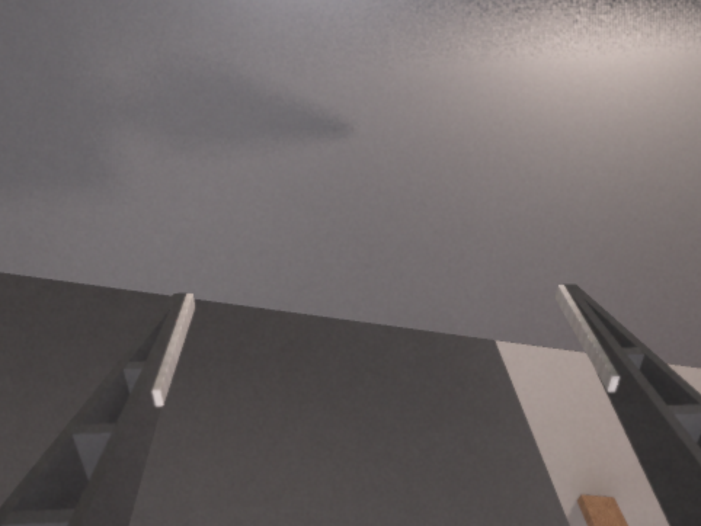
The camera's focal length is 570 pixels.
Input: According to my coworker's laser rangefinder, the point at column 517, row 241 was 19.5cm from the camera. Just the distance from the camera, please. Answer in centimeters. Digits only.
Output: 19.5
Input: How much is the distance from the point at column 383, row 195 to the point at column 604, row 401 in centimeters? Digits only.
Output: 139.1
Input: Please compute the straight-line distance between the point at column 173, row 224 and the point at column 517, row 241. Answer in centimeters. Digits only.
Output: 11.5
